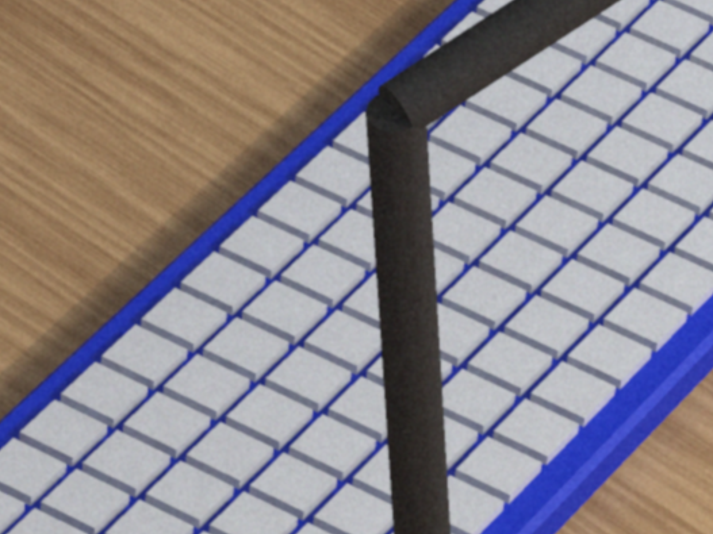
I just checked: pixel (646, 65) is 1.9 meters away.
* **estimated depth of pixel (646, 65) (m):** 1.9
